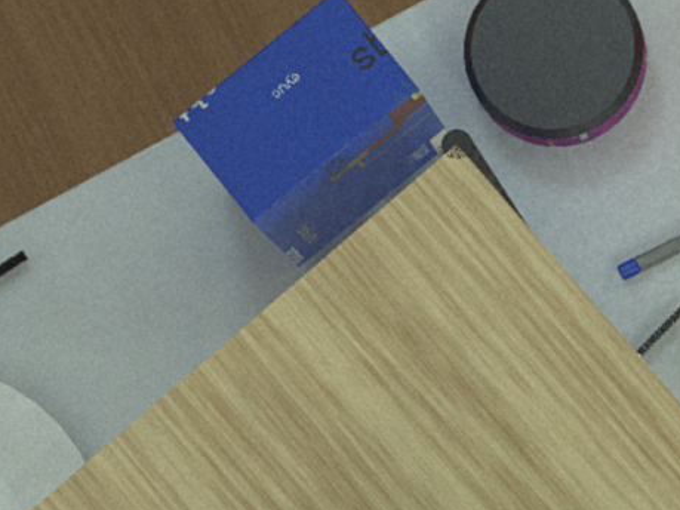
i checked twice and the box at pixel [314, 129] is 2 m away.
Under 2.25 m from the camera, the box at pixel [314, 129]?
Yes
